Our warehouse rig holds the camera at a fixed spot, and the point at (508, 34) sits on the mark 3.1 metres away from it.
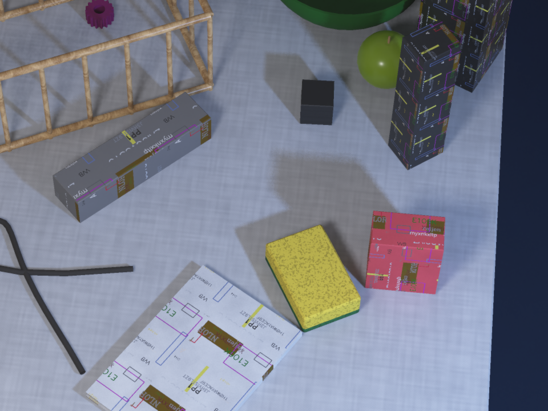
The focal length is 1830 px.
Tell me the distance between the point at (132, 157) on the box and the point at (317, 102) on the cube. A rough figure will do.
Roughly 0.2 metres
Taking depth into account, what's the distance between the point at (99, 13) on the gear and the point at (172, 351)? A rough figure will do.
Roughly 0.5 metres
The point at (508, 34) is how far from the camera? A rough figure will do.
3.1 metres
